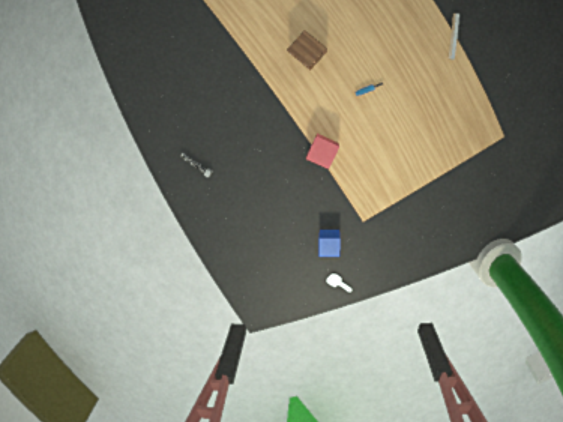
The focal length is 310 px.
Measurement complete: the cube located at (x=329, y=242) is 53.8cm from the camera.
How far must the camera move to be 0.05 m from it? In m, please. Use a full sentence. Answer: It works out to 0.488 m.
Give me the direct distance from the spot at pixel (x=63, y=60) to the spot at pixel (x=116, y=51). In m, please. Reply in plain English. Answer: Straight-line distance, the spot at pixel (x=63, y=60) to the spot at pixel (x=116, y=51): 1.438 m.
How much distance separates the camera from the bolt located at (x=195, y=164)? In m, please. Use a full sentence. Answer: The depth of the bolt located at (x=195, y=164) is 0.542 m.
